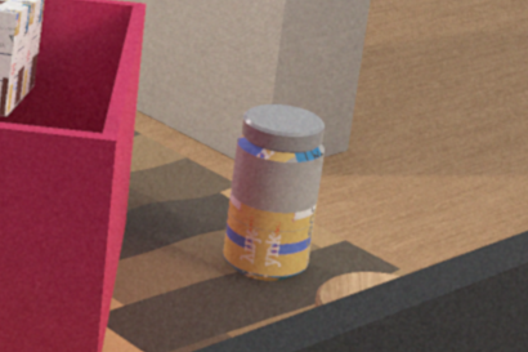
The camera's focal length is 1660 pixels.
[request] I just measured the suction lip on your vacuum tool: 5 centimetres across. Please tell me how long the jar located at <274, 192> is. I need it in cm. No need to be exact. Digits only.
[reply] 12
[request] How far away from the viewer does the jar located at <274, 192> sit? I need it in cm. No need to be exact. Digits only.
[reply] 114
